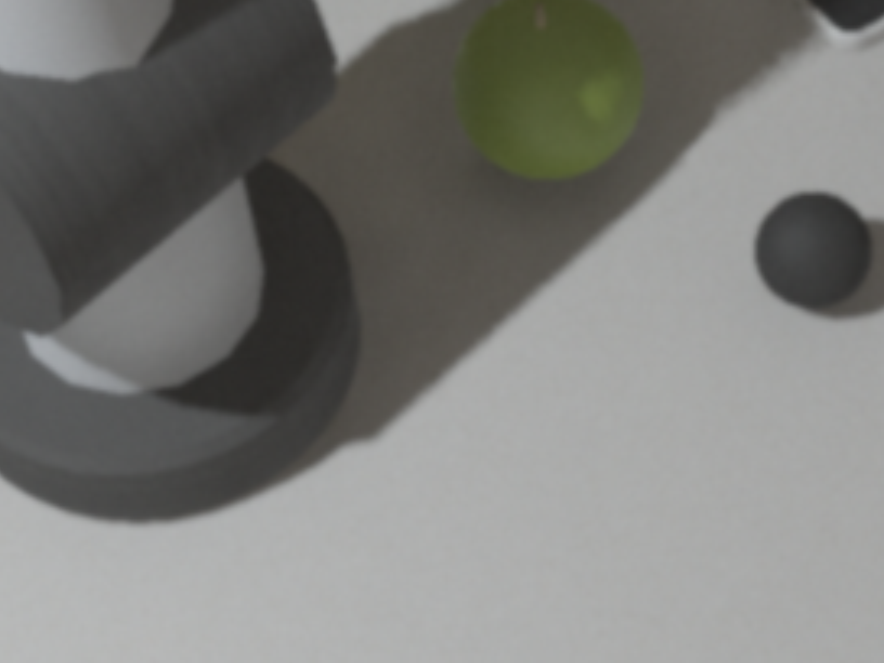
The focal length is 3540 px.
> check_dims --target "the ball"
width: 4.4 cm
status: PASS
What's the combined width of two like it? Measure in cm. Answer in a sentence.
That comes to 8.8 cm.
